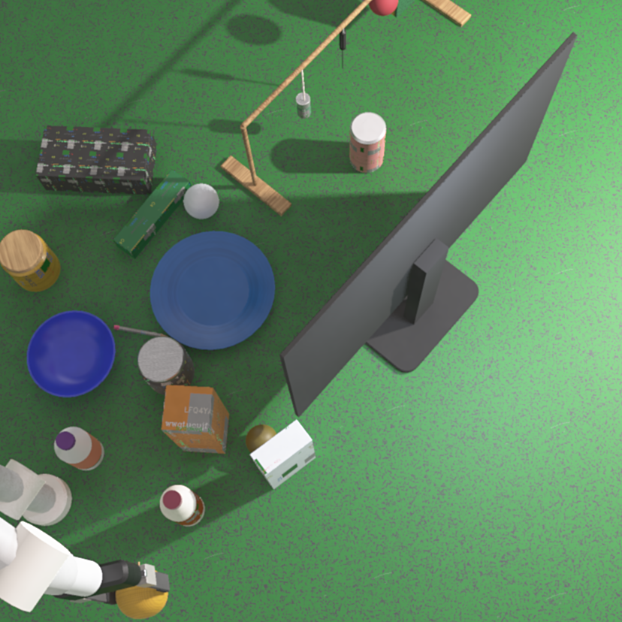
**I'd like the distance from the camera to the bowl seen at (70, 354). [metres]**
1.66 m

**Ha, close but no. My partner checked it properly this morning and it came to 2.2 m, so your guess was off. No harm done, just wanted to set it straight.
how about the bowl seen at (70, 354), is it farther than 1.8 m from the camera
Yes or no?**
Yes

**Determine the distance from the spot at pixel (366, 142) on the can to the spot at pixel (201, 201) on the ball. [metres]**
0.43 m

